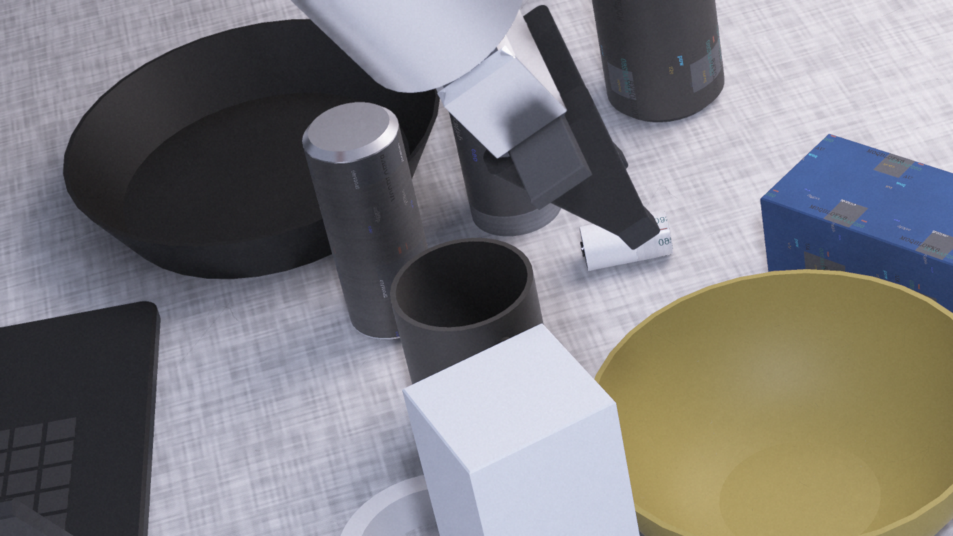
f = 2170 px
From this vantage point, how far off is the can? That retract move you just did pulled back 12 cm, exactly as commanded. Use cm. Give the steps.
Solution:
Real size ≈ 13.9 cm
Opposite edges: (343, 105), (399, 338)
Size in the image = √((399 - 343)² + (338 - 105)²) = 240 px
Depth = focal length · real size / size in the image = 2170 · 13.9 / 240 = 125.7 cm
